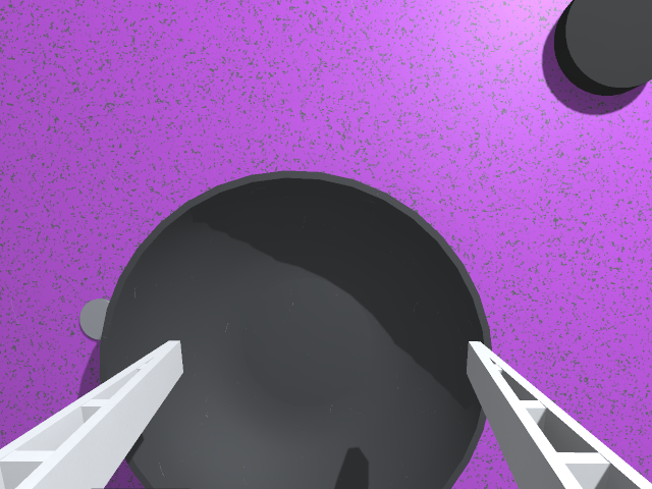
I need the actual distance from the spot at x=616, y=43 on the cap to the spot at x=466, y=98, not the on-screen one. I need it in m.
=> Just about 0.071 m.
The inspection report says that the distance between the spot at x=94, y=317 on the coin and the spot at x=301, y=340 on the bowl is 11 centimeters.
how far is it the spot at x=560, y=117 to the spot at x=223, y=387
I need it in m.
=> Straight line: 0.221 m.
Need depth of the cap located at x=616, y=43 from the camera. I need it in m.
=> 0.193 m from the camera.
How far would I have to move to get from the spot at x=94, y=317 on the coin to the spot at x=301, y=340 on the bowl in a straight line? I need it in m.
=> Straight line: 0.11 m.
